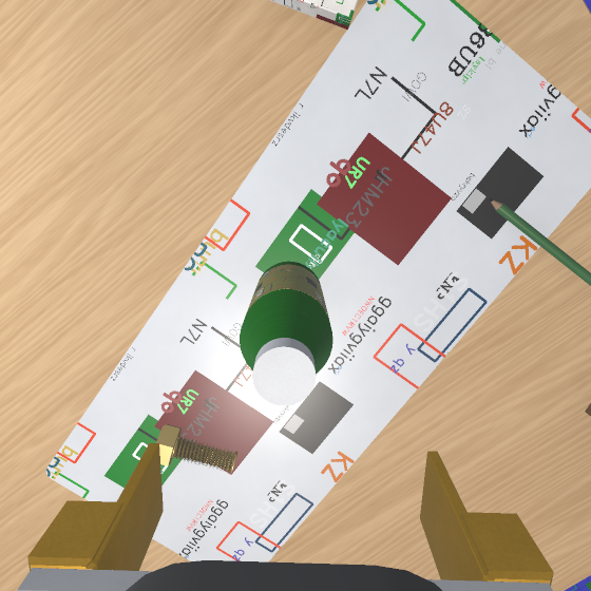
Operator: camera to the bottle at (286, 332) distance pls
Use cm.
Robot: 23.6 cm
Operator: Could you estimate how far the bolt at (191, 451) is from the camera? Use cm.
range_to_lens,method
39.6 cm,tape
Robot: 39.6 cm
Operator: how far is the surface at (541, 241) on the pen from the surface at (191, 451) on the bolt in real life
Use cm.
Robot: 33.6 cm
